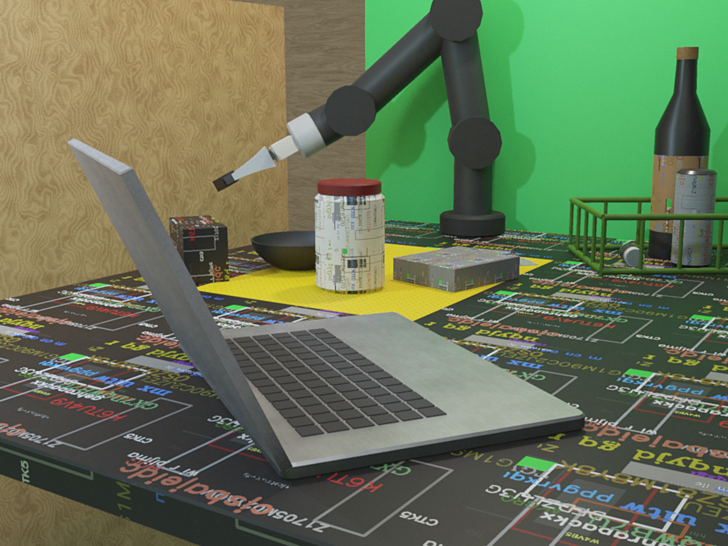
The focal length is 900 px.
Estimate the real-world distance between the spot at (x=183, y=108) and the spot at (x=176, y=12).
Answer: 0.163 meters
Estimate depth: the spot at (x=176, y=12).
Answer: 1.564 meters
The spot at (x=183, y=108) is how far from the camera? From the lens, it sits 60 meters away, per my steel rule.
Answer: 60 meters can't be right. It looks like about 1.601 meters.
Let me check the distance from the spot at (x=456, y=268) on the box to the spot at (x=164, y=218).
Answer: 0.678 meters
